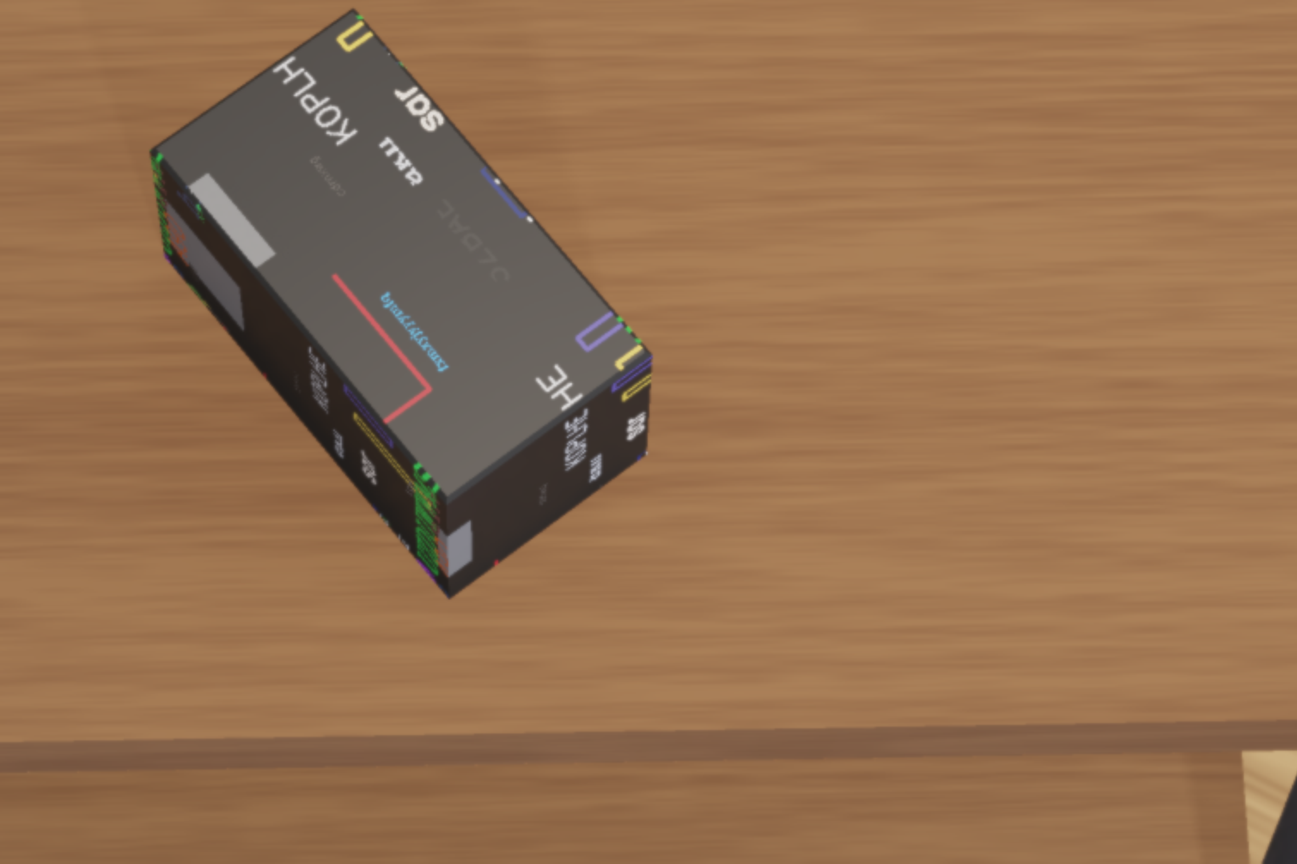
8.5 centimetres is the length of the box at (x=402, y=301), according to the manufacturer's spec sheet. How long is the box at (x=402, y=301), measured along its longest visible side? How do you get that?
Real size ≈ 8.5 cm (your figure)
No estimate is needed, so the answer is 8.5 cm.
